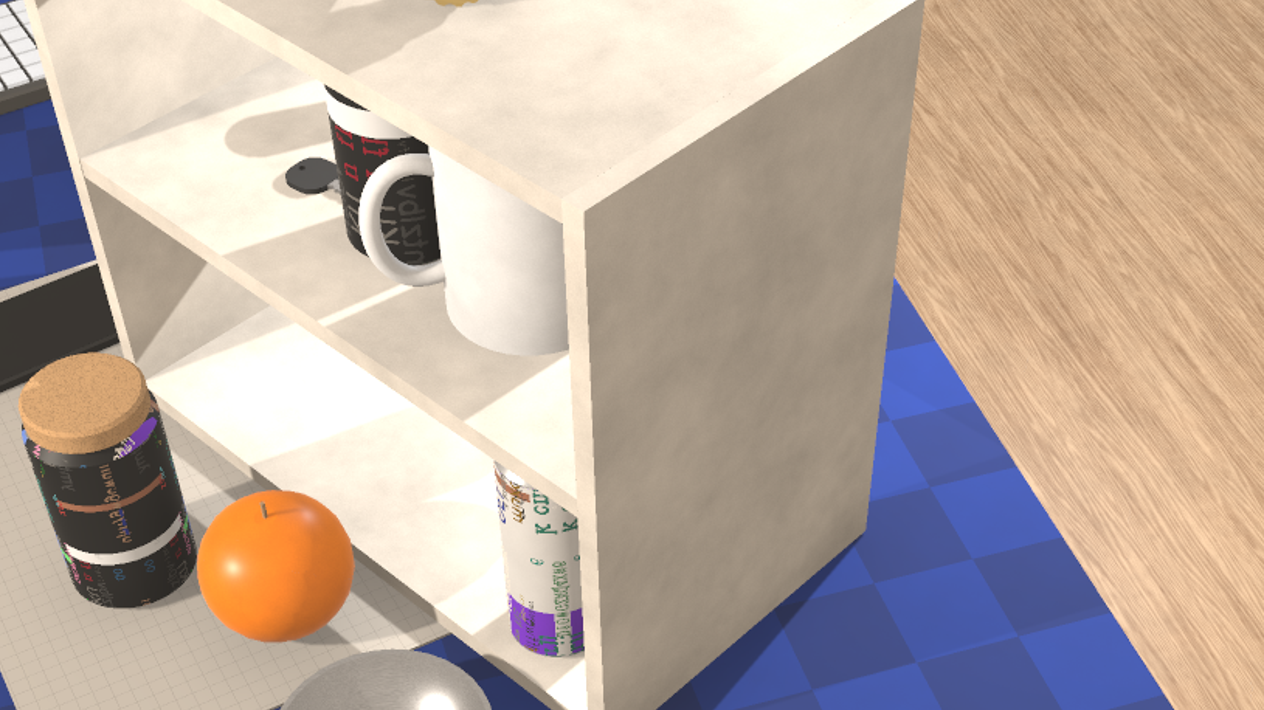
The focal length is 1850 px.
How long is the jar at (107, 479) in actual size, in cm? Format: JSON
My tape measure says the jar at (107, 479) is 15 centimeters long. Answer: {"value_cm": 15}
